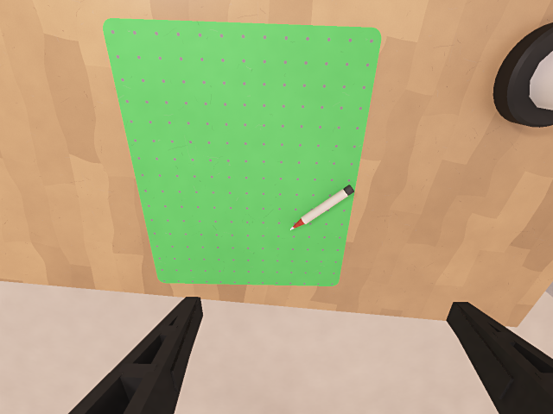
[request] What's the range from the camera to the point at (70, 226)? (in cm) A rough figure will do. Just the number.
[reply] 34
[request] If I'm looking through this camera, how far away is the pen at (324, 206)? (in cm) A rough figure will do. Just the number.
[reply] 31
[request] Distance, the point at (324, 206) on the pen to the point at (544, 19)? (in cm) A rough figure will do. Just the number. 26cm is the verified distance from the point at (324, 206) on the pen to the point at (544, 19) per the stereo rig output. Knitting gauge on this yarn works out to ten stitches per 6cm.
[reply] 26
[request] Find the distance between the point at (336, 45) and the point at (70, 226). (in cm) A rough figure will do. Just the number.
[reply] 37
